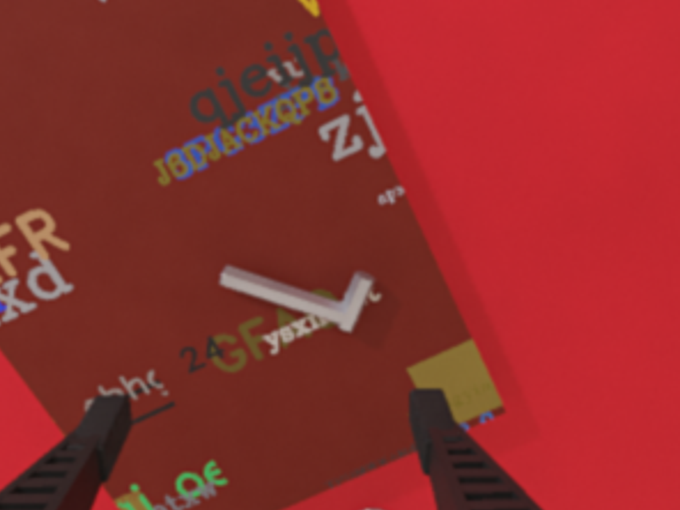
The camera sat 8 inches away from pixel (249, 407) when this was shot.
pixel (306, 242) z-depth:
7 inches.
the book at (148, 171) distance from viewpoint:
7 inches.
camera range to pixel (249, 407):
8 inches.
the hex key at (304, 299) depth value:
7 inches.
